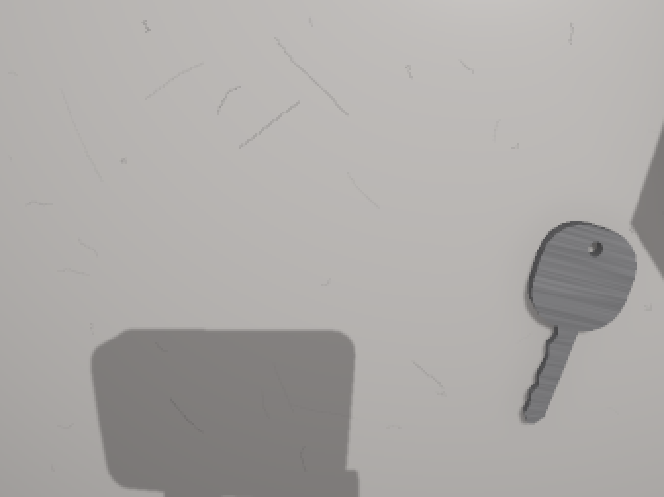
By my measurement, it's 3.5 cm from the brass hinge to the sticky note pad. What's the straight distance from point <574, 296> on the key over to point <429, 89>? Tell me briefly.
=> Close to 6 cm.
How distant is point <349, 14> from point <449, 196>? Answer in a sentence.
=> I get 4.7 cm.
